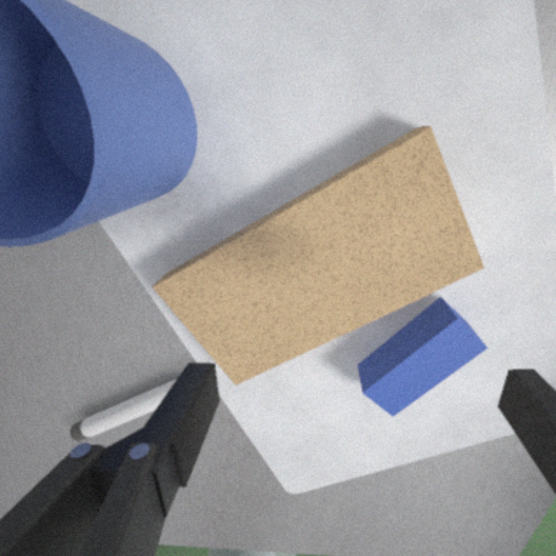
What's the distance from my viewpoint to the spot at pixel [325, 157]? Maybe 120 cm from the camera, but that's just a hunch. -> 20.4 cm
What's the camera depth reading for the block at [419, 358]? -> 21.4 cm
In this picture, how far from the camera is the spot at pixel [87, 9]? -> 19.2 cm
